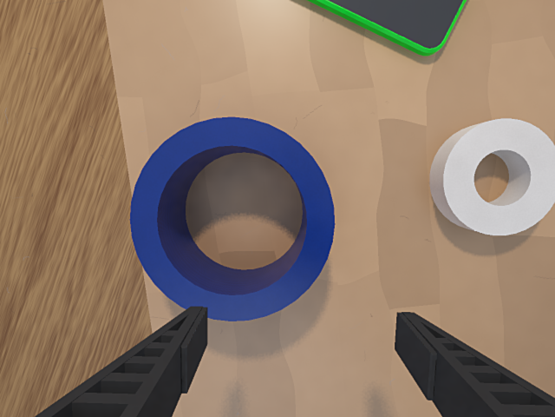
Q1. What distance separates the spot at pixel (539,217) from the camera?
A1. 194 mm.

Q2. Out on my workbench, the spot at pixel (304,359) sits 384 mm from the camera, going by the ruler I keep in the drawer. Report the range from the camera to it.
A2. 384 mm.

